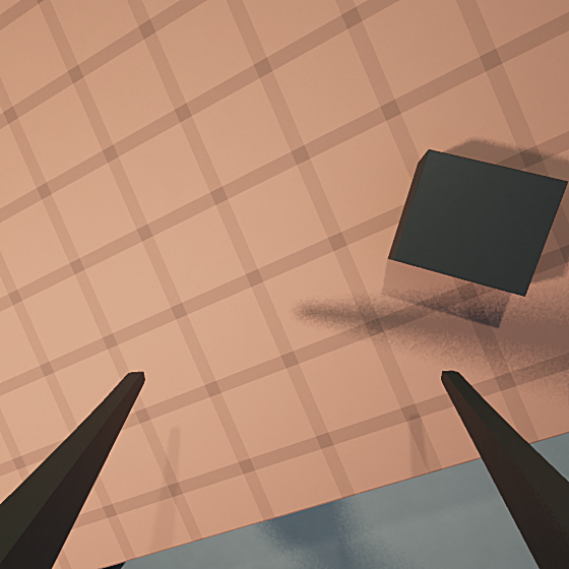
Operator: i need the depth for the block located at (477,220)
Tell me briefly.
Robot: Close to 6 inches.
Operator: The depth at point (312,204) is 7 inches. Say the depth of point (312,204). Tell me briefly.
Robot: Based on your figure, 7 inches.
